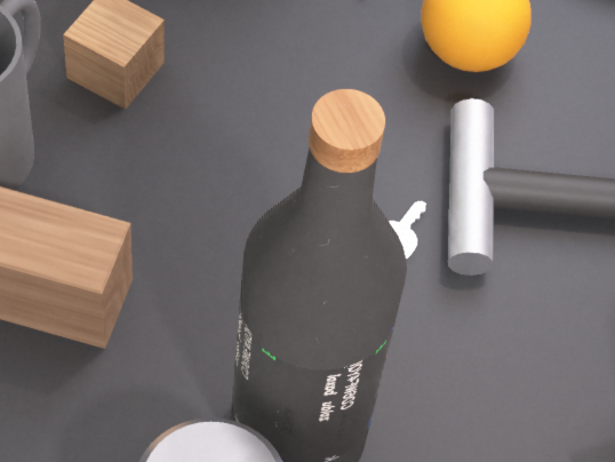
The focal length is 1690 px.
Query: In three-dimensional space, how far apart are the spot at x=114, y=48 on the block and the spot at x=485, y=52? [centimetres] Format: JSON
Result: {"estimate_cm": 22.6}
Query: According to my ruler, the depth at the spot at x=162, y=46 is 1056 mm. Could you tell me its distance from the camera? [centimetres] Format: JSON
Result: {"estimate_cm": 105.6}
